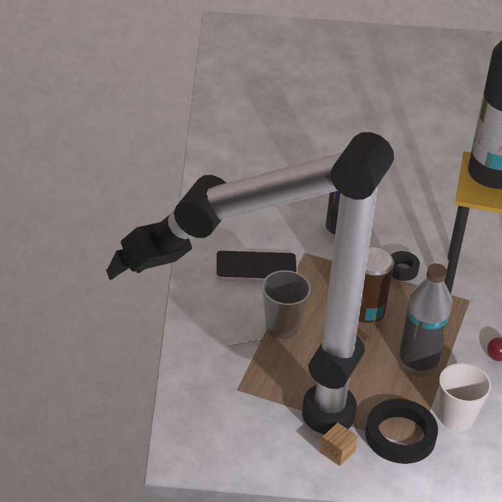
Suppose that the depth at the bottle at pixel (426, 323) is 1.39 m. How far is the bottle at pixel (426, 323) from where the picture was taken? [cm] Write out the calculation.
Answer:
Distance ≈ 139.0 cm (your figure)
No estimate is needed, so the answer is 139.0 cm.
